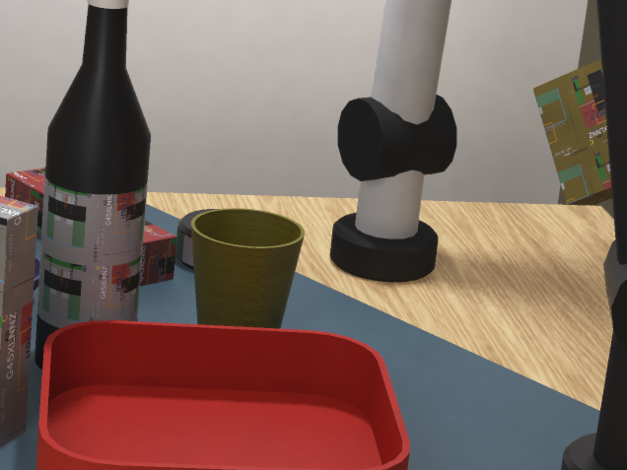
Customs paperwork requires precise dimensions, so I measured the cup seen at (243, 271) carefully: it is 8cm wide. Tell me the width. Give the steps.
Physical size ≈ 8.0 cm (as stated)
So the width is 8.0 cm.
